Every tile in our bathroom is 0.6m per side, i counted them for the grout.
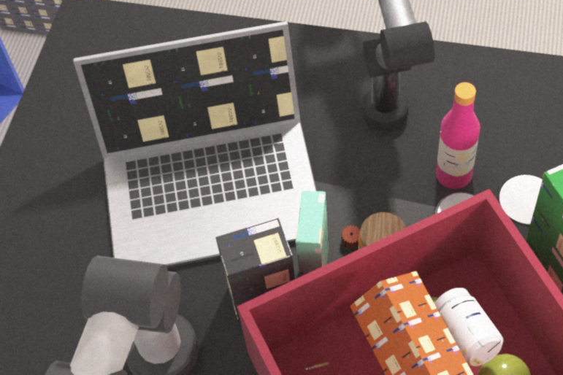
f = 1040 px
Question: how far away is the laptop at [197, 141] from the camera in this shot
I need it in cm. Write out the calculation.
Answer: Physical size ≈ 33.4 cm
Endpoints: (104, 165), (302, 131)
Apparent size = √((302 − 104)² + (165 − 131)²) = 201 px
Distance from the camera = focal length × physical size ÷ apparent size = 1040 × 33.4 ÷ 201 = 172.8 cm
